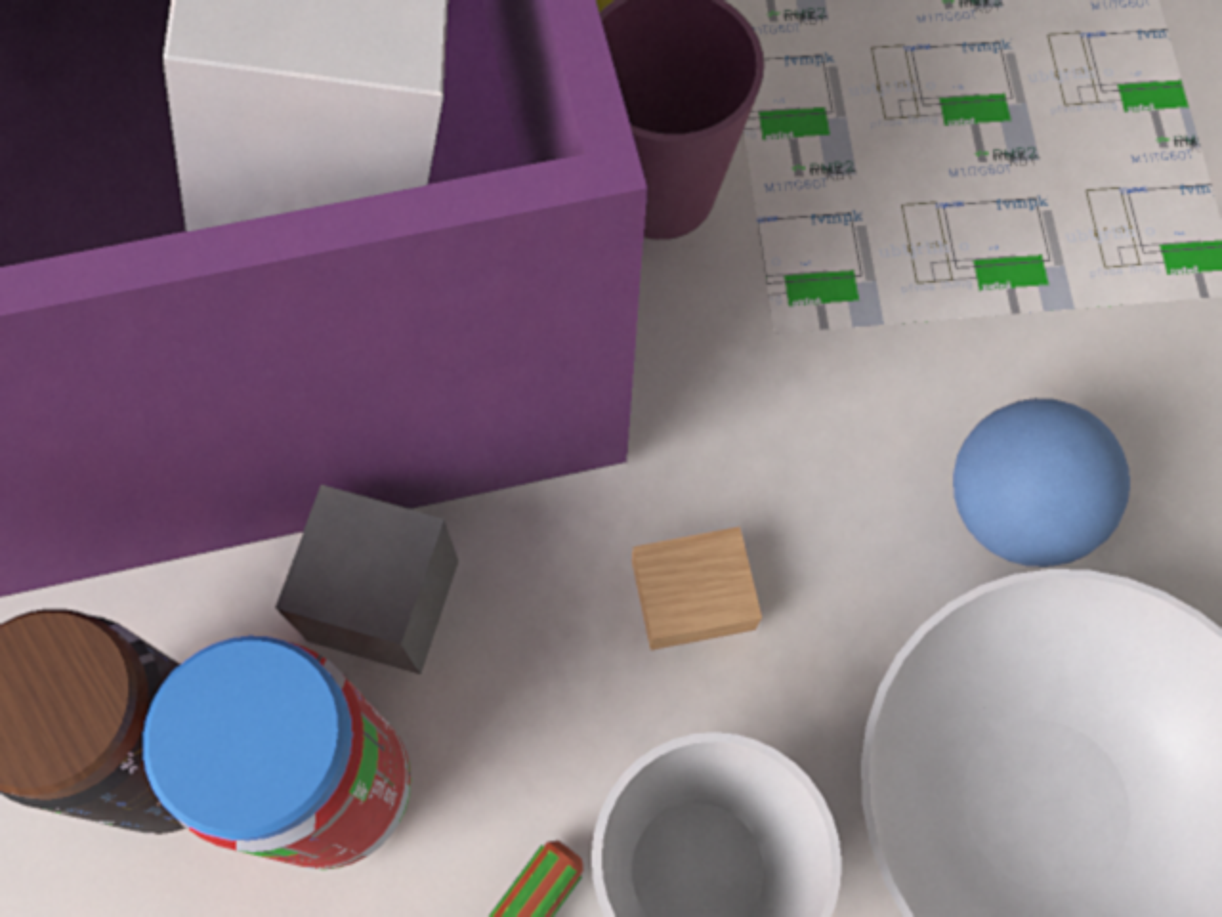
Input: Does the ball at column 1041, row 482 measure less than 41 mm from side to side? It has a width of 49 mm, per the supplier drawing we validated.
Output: No.
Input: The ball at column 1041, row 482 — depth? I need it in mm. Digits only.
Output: 380
